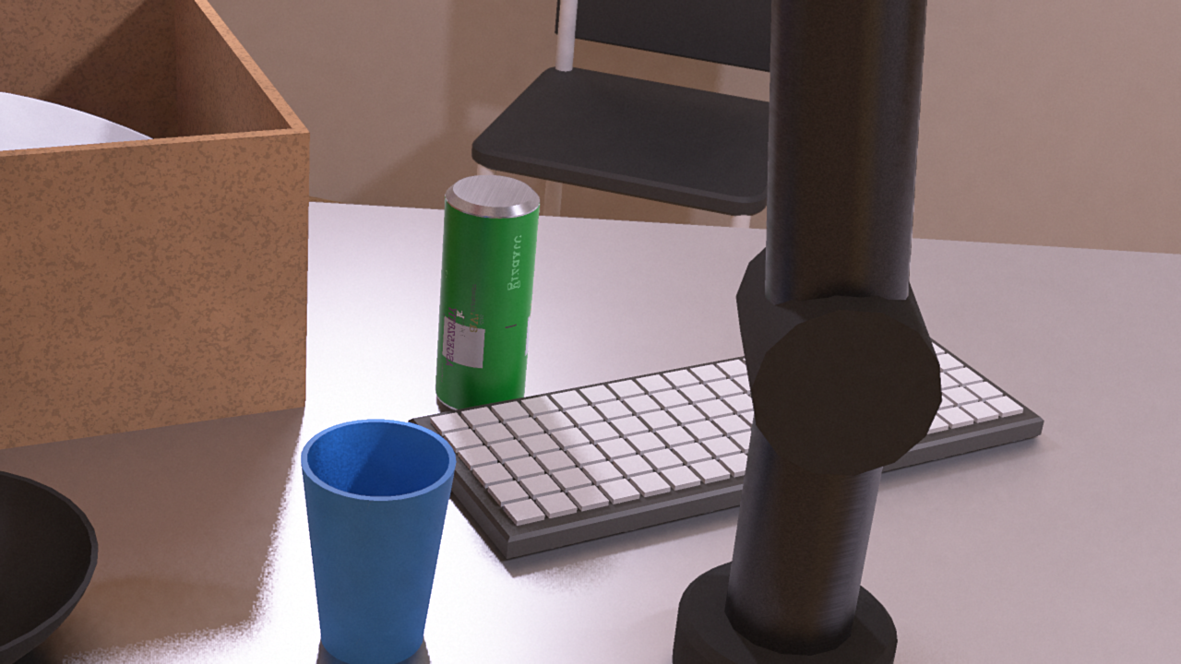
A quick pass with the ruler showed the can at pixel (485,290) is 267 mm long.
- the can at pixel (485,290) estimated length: 267 mm
